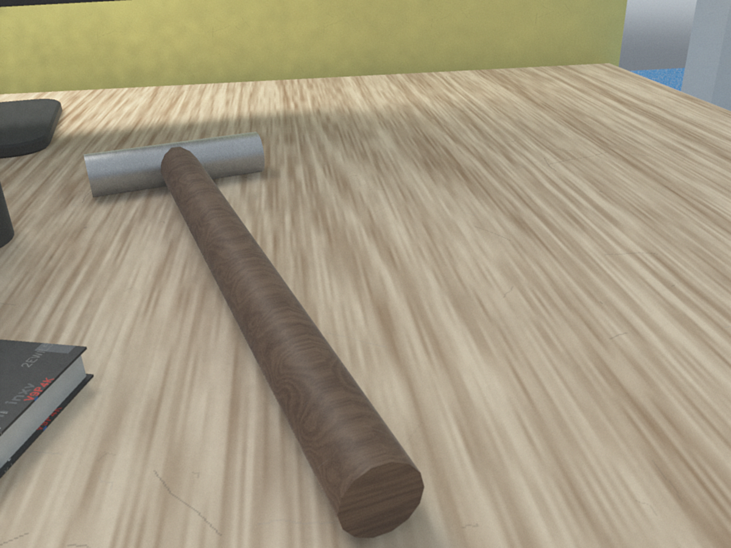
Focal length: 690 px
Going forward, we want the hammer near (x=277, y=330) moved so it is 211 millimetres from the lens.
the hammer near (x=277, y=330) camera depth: 238 millimetres
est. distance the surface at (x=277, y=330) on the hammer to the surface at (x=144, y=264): 137 millimetres
